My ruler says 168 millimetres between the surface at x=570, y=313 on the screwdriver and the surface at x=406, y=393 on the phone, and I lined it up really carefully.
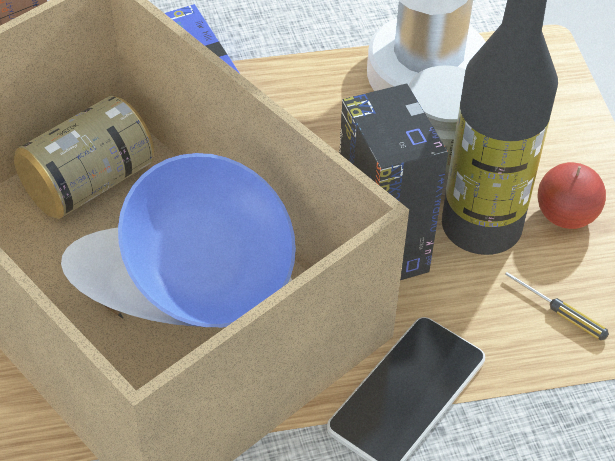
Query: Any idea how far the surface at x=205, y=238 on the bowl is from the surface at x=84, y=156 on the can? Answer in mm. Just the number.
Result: 168
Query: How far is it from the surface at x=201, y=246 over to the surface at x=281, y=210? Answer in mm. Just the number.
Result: 72
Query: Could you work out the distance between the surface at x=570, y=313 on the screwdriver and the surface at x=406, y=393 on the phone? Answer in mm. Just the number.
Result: 168
